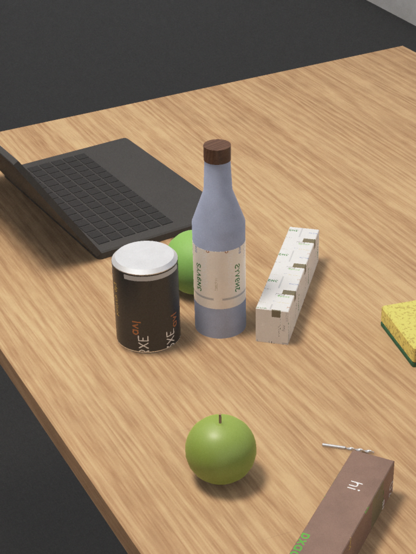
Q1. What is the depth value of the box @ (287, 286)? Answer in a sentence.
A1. The box @ (287, 286) sits 1.47 meters from the camera.

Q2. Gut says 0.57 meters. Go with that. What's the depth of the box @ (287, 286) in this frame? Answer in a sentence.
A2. Measured from the camera, the box @ (287, 286) is 1.47 meters away.

